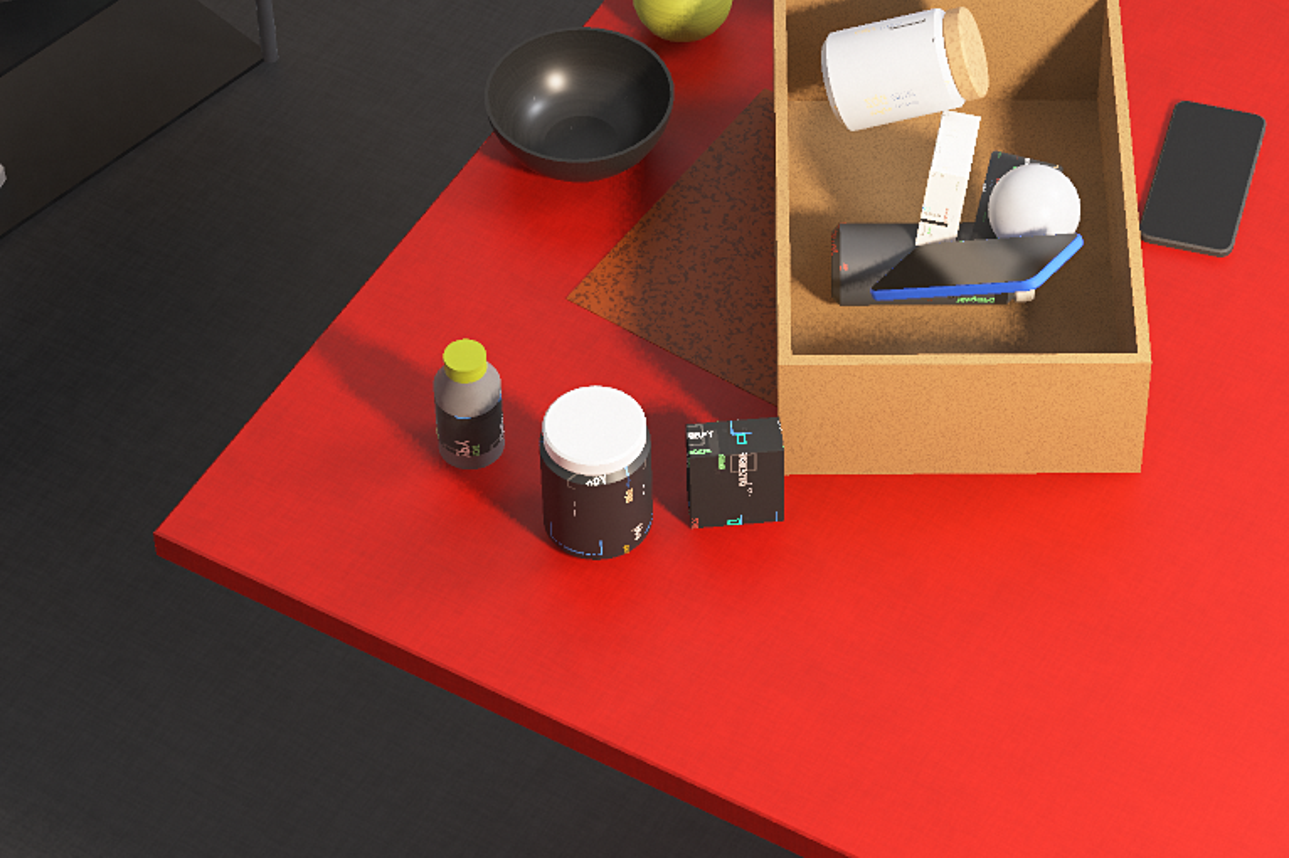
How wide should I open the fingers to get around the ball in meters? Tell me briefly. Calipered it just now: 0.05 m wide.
0.05 m

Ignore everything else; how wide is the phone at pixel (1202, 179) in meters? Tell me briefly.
0.06 m wide.

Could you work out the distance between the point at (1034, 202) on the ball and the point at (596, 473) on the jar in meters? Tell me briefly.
Straight line: 0.3 m.

